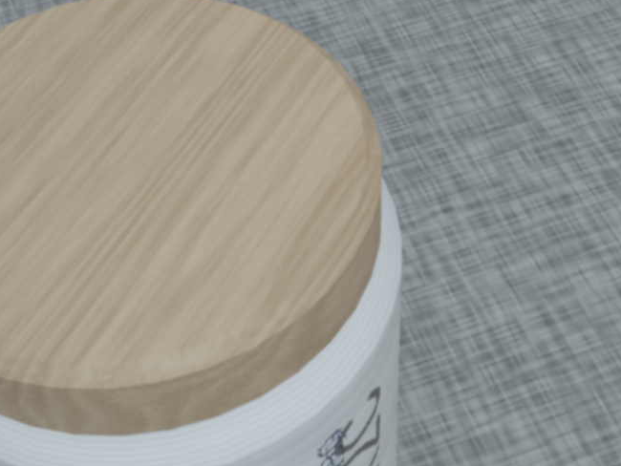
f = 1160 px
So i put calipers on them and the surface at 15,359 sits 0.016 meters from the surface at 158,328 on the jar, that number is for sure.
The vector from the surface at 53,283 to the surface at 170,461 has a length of 0.026 meters.
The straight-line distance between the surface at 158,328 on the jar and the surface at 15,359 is 0.016 meters.
